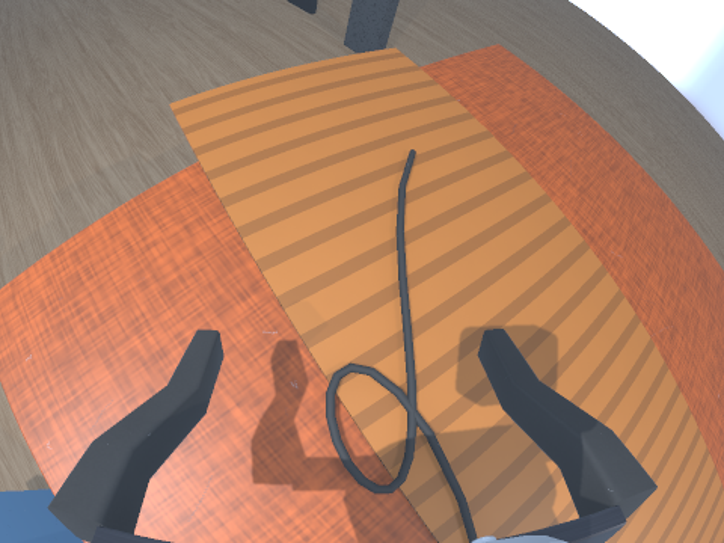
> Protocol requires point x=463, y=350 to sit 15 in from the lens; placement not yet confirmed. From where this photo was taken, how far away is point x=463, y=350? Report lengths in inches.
about 8.2 in
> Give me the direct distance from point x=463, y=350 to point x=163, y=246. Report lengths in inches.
about 7.1 in
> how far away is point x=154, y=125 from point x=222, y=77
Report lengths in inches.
about 13 in
